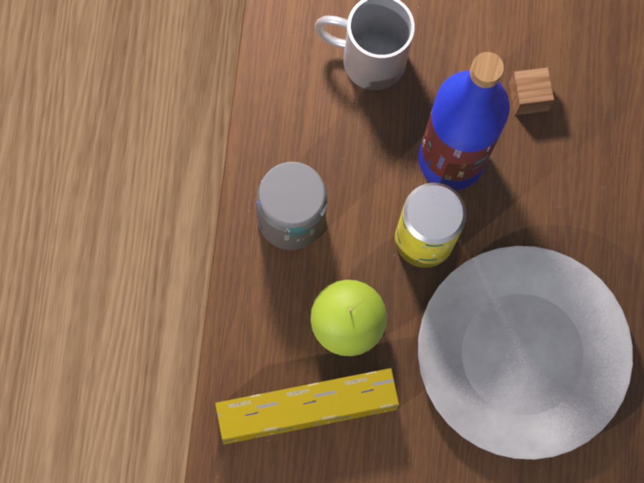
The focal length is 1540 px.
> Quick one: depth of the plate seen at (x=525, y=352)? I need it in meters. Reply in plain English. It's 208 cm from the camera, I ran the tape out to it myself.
The camera sees the plate seen at (x=525, y=352) at a depth of 2.08 m.
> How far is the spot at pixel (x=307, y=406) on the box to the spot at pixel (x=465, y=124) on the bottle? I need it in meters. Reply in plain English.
A straight line from the spot at pixel (x=307, y=406) on the box to the spot at pixel (x=465, y=124) on the bottle would be 0.42 m long.
